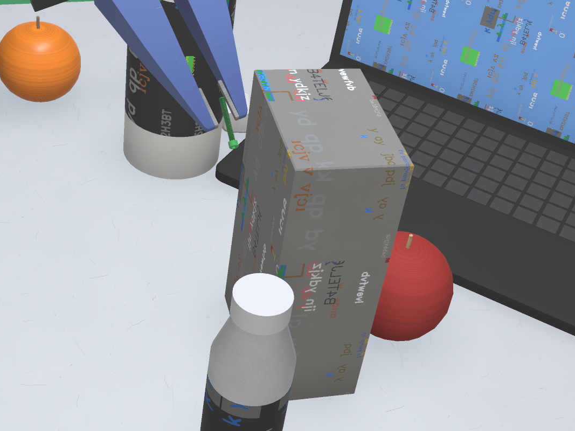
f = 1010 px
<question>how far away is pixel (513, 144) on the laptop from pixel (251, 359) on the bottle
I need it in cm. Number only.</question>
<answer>44.2</answer>
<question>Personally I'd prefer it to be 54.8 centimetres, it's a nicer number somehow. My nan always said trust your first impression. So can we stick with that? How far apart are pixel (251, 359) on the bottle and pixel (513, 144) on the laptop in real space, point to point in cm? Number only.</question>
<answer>44.2</answer>
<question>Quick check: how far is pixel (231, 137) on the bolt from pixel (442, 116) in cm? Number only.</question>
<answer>42.5</answer>
